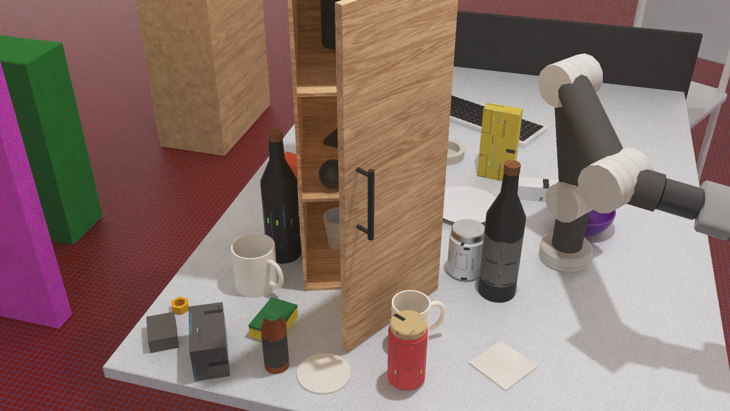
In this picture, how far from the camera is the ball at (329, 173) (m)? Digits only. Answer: 1.42
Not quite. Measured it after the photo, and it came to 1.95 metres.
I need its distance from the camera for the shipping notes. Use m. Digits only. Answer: 1.95
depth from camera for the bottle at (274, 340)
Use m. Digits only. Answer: 1.8
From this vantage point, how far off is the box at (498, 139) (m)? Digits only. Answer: 2.54
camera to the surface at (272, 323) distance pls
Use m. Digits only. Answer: 1.78
